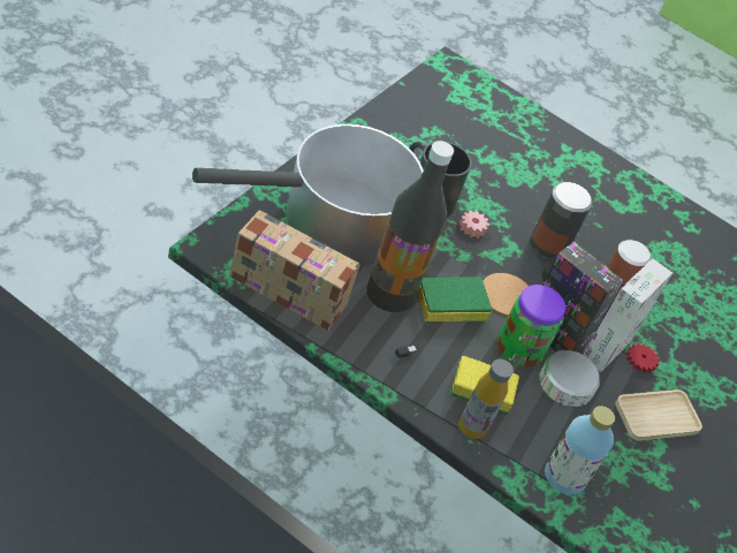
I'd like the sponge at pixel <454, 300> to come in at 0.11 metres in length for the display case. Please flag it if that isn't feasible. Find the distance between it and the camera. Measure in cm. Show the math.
Actual span ≈ 10.7 cm
Edges: (419, 299), (488, 299)
Apparent span = 488 − 419 = 69 px
Focal length ≈ 1190 px
Depth = focal length × actual span ÷ apparent span = 1190 × 10.7 ÷ 69 = 184.5 cm
